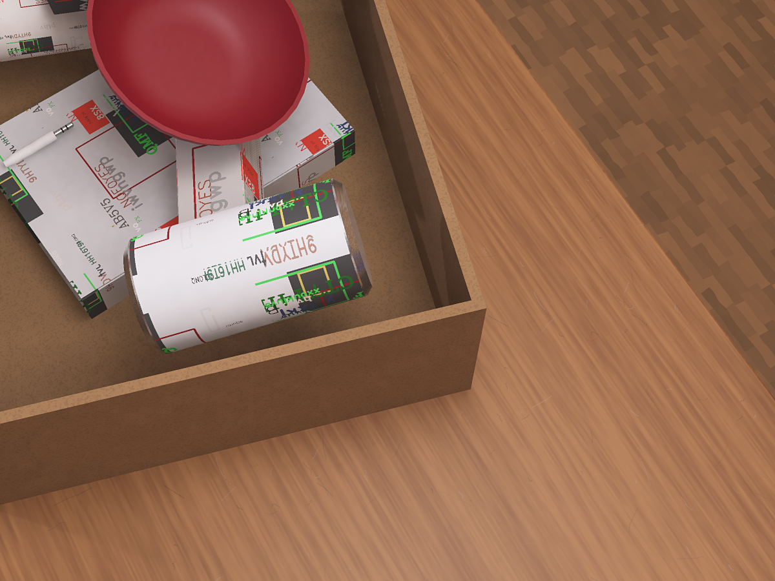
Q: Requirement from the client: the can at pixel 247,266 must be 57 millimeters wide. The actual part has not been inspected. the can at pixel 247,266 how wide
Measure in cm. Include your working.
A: Distance ≈ 65.4 cm
Endpoints: (228, 209), (262, 325)
Size in pixels = √((262 − 228)² + (325 − 209)²) = 121 px
Focal length ≈ 1230 px
Real size = distance × size in pixels / focal length = 65.4 × 121 / 1230 = 6.4 cm
